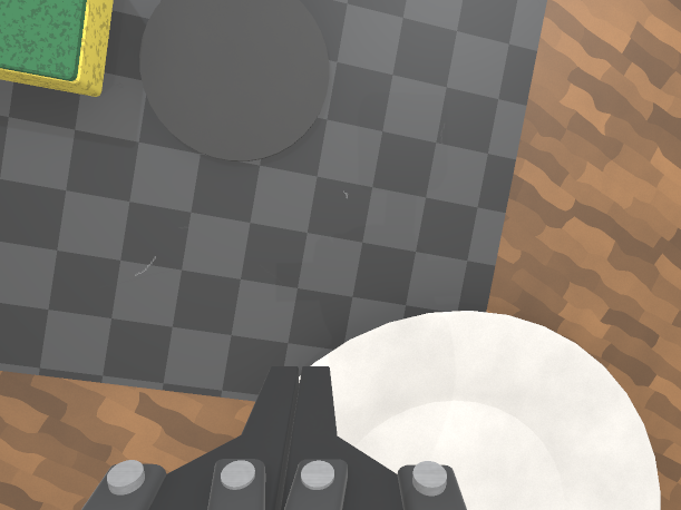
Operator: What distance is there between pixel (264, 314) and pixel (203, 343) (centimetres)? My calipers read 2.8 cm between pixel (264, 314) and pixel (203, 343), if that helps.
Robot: 2.8 cm.
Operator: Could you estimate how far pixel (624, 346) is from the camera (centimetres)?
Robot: 24 cm.
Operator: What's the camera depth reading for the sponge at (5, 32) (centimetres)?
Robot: 17.1 cm.
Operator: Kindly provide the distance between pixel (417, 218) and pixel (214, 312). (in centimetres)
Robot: 9.5 cm.
